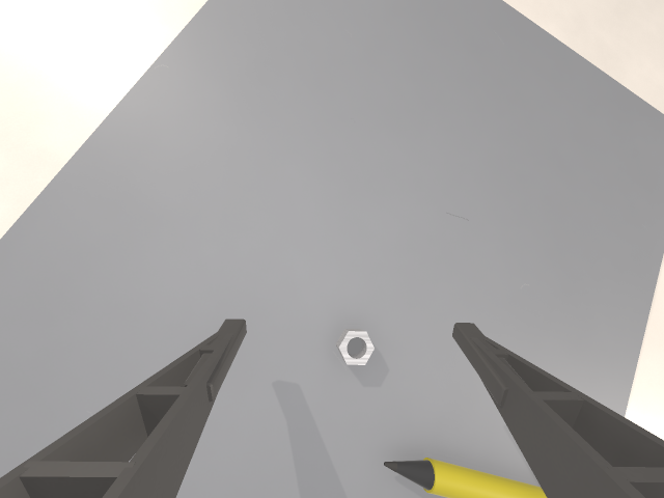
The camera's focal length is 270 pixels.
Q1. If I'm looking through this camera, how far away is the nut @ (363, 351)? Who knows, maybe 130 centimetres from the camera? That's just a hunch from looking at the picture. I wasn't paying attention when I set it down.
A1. 13.6 centimetres

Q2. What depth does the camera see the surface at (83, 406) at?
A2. 11.7 centimetres

